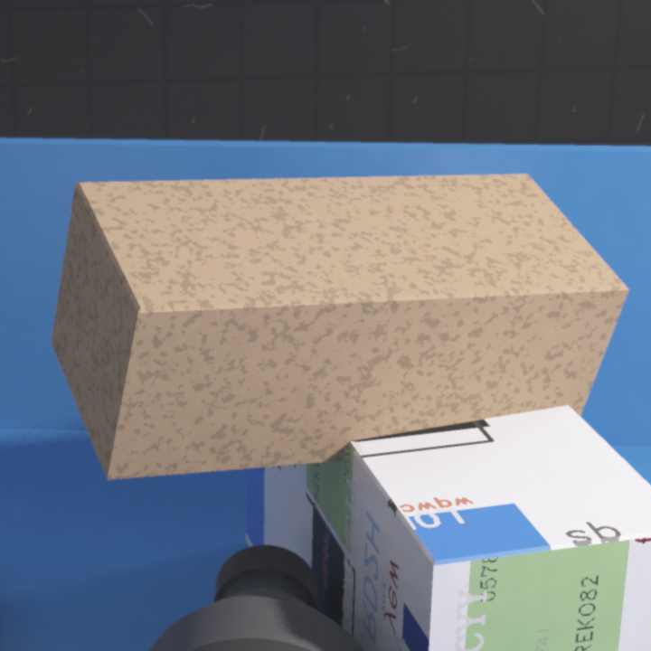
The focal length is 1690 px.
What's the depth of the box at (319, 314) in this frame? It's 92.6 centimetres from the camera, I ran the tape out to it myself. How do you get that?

Depth = 92.6 cm (as stated)
Answer: 92.6 cm
